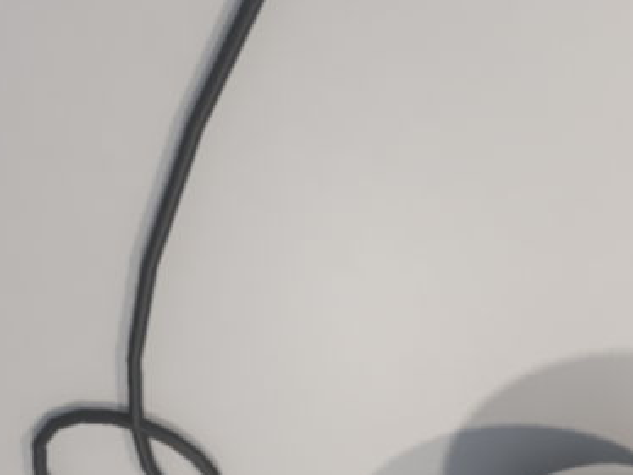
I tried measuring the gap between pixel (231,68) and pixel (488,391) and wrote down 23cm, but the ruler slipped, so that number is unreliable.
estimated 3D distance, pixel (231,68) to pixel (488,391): 15.8cm
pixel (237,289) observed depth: 30.7cm
